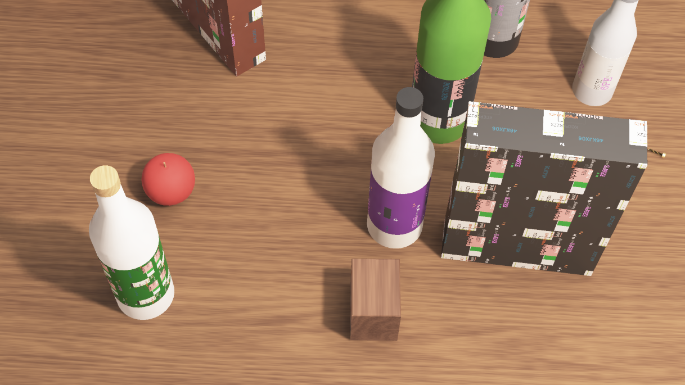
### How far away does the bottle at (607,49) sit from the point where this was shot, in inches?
Around 56.9 in.

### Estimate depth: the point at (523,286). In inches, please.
Around 55.7 in.

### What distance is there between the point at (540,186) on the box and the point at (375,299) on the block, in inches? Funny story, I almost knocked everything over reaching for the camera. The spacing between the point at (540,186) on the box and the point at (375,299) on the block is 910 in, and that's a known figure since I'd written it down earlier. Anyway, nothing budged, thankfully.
Roughly 9.7 in. The 910 in figure must have the wrong number or unit.

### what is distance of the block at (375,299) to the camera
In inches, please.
Around 51.7 in.

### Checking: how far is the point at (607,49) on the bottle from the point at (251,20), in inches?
Around 19.3 in.

